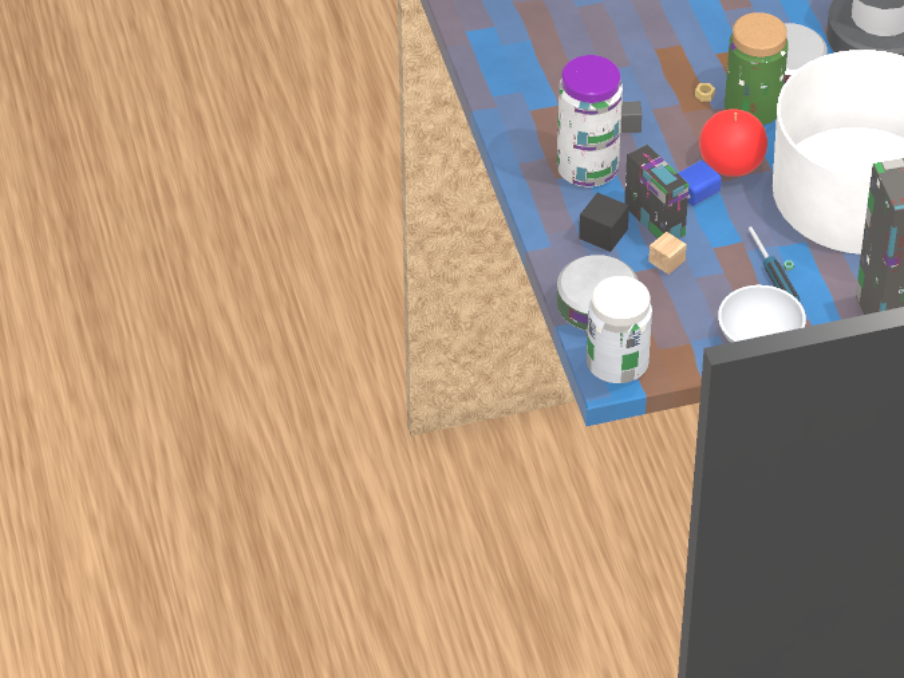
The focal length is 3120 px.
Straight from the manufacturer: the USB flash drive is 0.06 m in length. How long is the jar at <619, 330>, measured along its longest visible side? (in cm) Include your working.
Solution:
Distance ≈ 316.2 cm
Opposite edges: (616, 382), (621, 277)
Size in pixels = √((621 − 616)² + (382 − 277)²) = 105 px
Physical size = distance × size in pixels / focal length = 316.2 × 105 / 3120 = 10.6 cm
